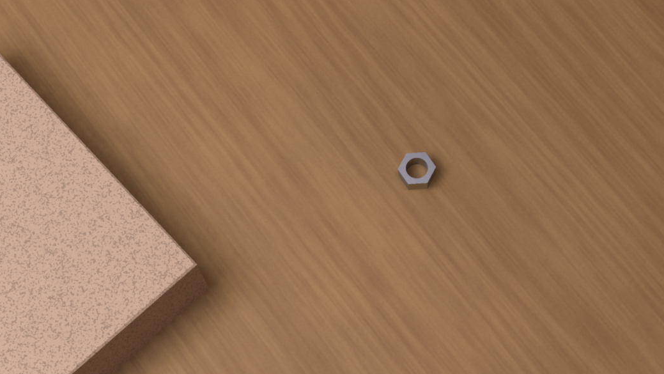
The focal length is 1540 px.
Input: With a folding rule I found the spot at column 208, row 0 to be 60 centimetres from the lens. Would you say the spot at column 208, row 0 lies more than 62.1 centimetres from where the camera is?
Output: Nope
